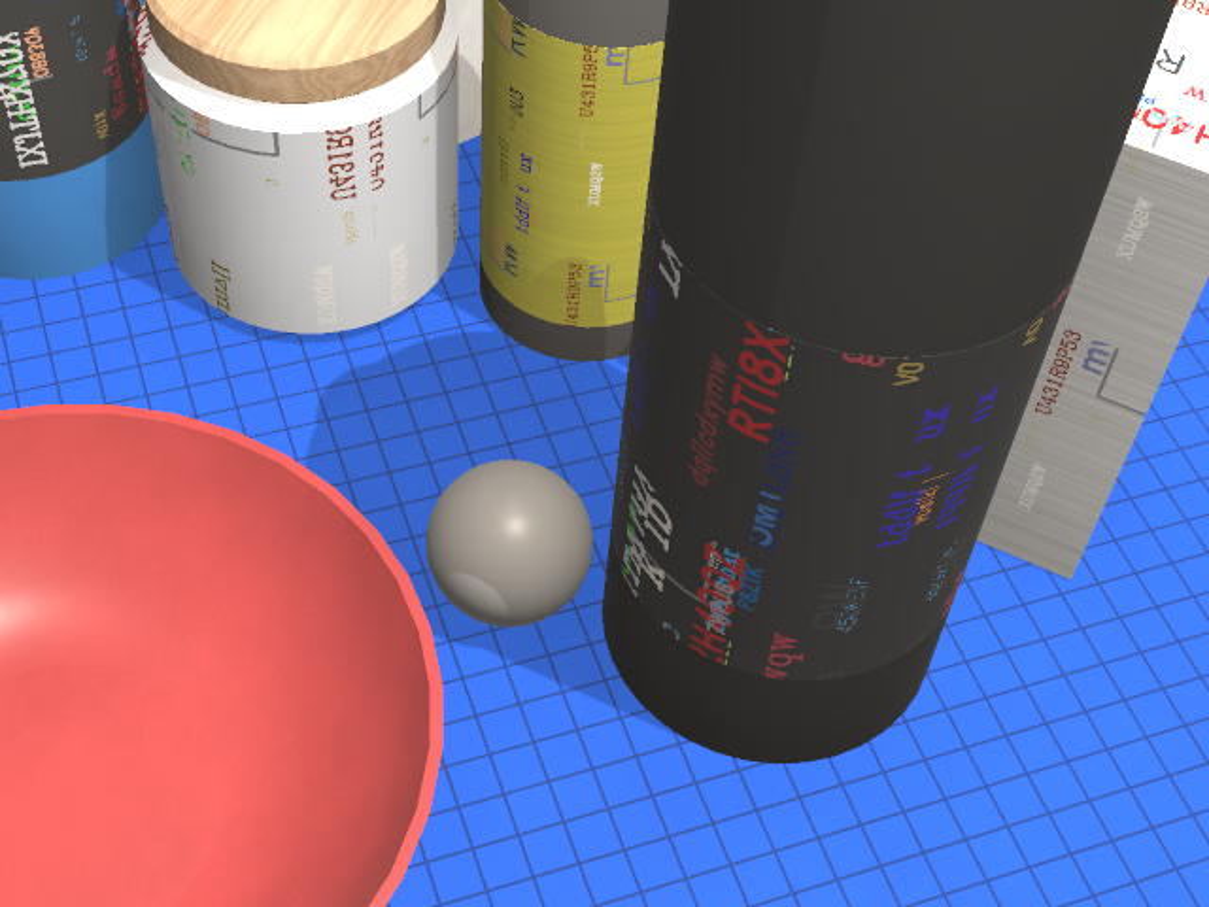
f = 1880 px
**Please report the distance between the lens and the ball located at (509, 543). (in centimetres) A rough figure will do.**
46 cm.

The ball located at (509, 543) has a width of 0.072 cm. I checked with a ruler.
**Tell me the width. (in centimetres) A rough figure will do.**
About 4 cm, going by the photo. Is 0.072 cm a typo?

